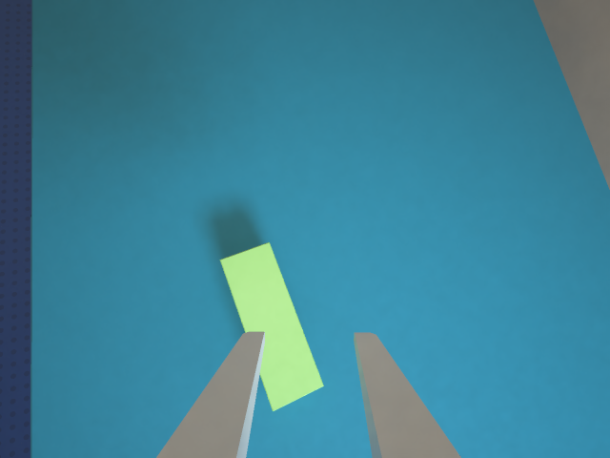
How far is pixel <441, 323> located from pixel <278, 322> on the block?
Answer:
148 millimetres
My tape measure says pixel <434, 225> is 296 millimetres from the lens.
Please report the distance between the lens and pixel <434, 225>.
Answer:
296 millimetres
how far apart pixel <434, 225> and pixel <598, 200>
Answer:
205 millimetres
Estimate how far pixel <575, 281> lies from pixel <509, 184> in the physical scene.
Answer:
116 millimetres
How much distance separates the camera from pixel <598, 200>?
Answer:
338 millimetres
